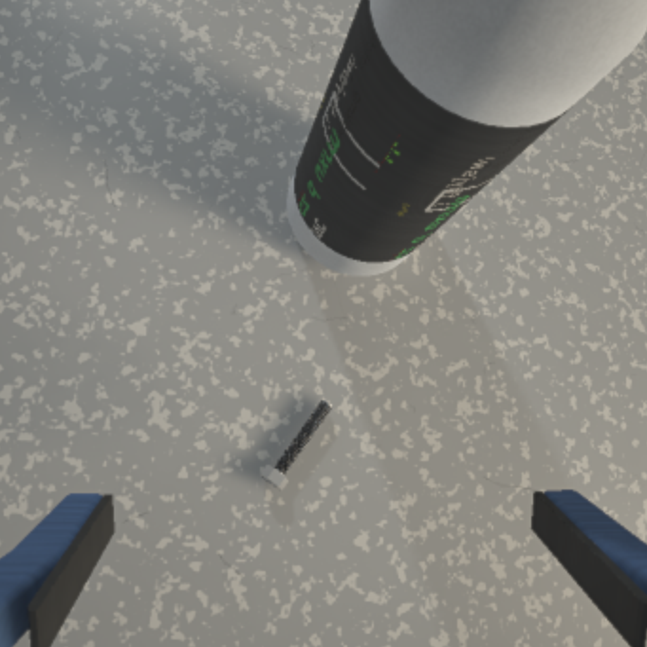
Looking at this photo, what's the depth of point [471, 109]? 113 millimetres
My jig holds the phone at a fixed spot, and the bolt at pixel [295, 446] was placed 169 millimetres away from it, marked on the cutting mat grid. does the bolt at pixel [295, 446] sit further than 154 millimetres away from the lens yep
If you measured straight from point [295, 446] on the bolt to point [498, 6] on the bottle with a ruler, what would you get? 125 millimetres
